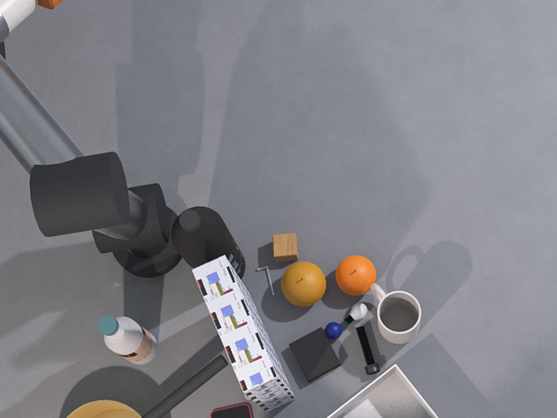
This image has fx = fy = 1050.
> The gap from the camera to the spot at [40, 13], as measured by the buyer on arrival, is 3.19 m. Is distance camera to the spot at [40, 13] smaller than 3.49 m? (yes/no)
yes
